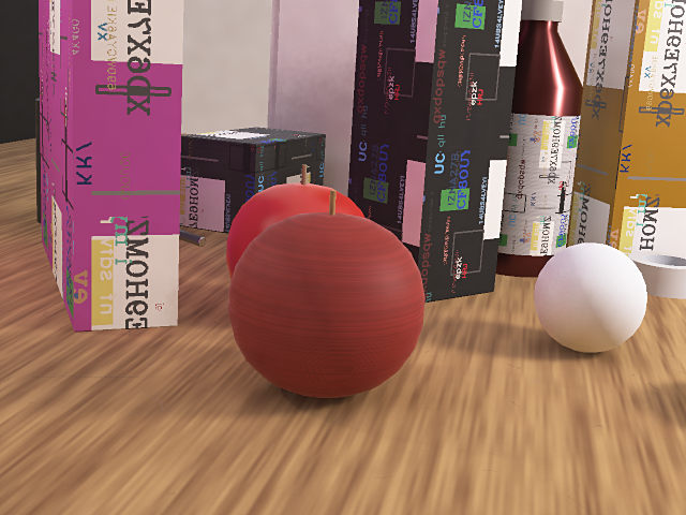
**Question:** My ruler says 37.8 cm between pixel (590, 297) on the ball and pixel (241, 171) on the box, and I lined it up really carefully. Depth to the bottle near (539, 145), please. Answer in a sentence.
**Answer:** Seen from the camera, the bottle near (539, 145) lies at a depth of 70.8 cm.

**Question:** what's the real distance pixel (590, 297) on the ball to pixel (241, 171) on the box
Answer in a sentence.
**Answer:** Between pixel (590, 297) on the ball and pixel (241, 171) on the box, the distance is 37.8 cm.

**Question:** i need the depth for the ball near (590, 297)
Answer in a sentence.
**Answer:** Measured from the camera, the ball near (590, 297) is 52.1 cm away.

